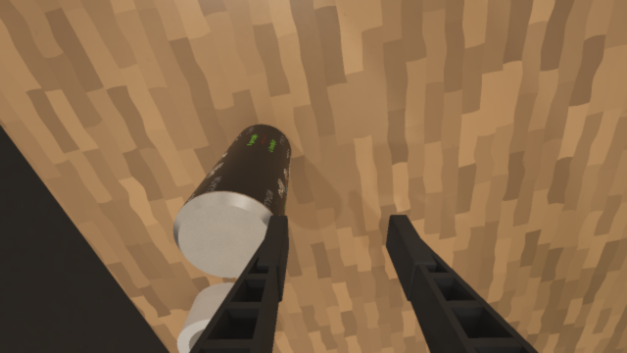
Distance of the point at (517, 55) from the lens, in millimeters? 218
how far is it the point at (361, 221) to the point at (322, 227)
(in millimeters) 44
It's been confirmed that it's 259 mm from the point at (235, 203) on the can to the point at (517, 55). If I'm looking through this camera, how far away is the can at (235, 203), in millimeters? 116
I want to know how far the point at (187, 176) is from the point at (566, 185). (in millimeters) 398
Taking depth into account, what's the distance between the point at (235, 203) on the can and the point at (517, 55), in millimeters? 259
